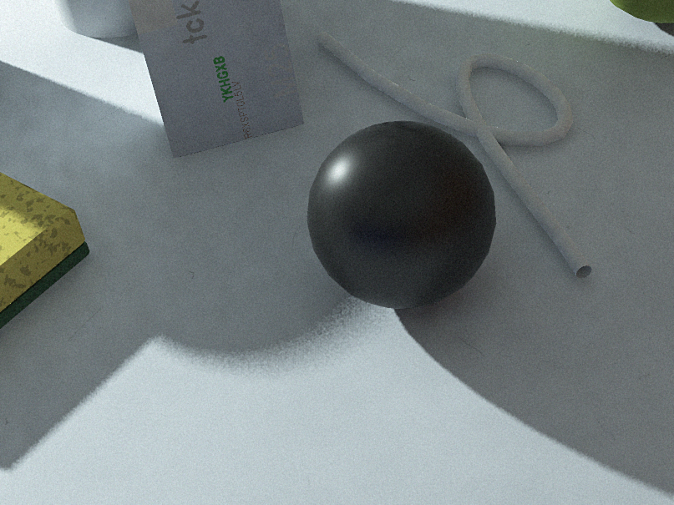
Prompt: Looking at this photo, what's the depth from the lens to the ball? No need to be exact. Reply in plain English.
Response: Somewhere near 0.42 m.

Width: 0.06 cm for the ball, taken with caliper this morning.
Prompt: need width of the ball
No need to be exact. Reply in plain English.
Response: I think there's been a mix-up: it looks like 0.06 m, not 0.06 cm.

